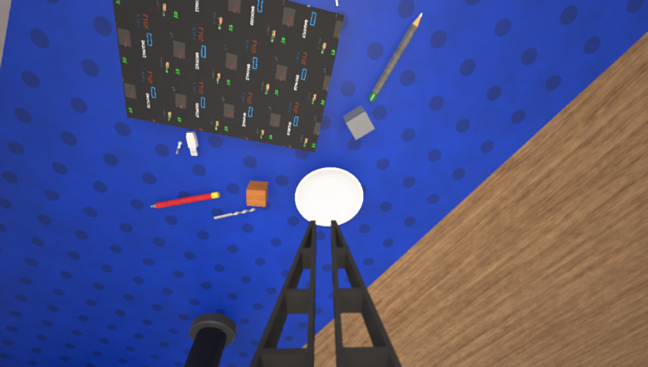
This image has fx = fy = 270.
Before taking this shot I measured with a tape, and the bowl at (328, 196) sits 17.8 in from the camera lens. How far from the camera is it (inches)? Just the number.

17.8

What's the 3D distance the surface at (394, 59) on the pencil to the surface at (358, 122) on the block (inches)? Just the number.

3.7

